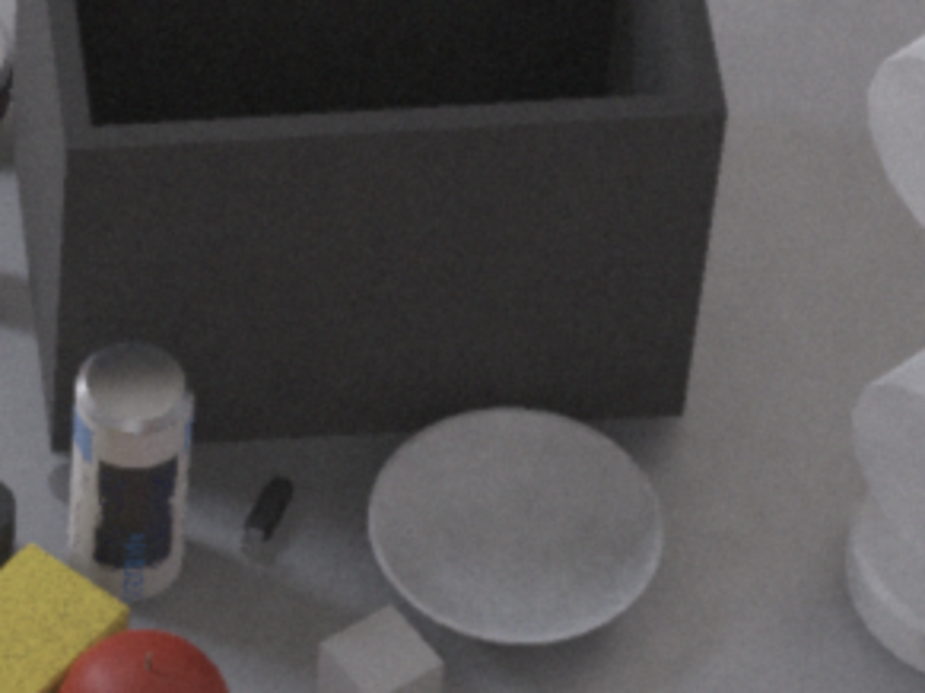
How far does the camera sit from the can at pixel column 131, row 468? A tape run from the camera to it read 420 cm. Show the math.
Depth ≈ 420.0 cm (from the question)
So the depth is 420.0 cm.
